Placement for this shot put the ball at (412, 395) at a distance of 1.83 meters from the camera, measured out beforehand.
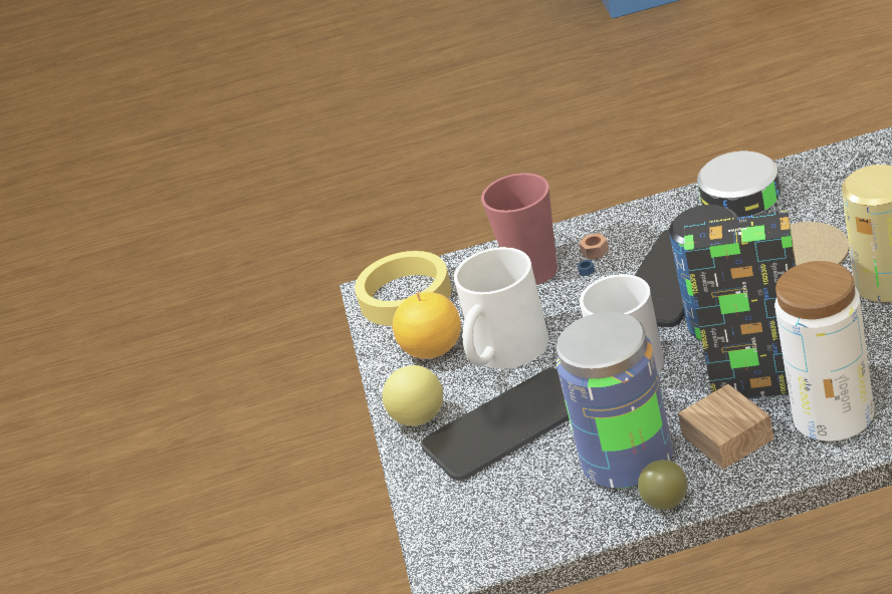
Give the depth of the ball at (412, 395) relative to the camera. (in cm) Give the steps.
Depth ≈ 183.0 cm (from the question)
There's nothing to calculate: the depth is 183.0 cm.
